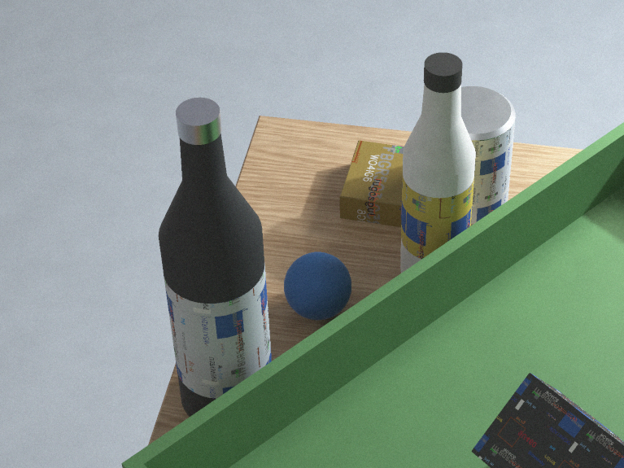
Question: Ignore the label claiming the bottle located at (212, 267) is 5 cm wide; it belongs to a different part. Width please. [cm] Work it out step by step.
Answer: Depth ≈ 103.0 cm
Endpoints: (162, 261), (263, 247)
Apparent span = sqrt((263 - 162)^2 + (261 - 247)^2) = 102 px
Focal length ≈ 1420 px
Physical span = depth * apparent span / focal length = 103.0 * 102 / 1420 = 7.4 cm
